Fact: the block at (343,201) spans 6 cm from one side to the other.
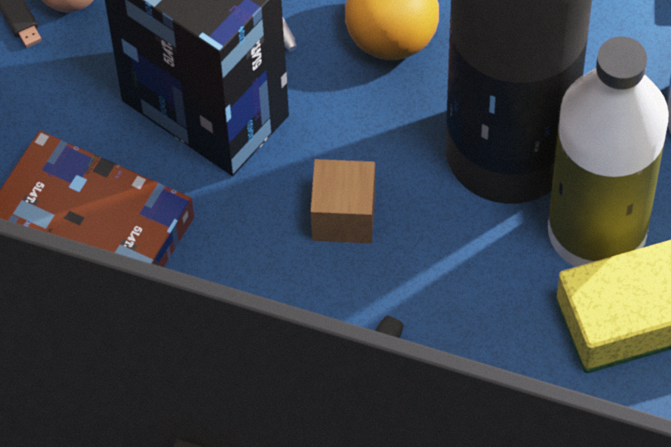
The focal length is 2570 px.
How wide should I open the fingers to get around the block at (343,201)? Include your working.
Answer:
True size = 6.0 cm, as given
So the width is 6.0 cm.
